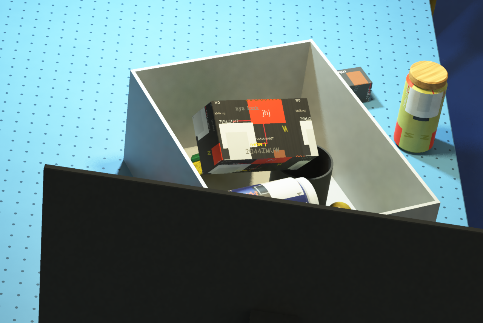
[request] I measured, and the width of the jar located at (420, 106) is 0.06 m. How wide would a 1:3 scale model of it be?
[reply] 0.02 m
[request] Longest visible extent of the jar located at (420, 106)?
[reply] 0.14 m
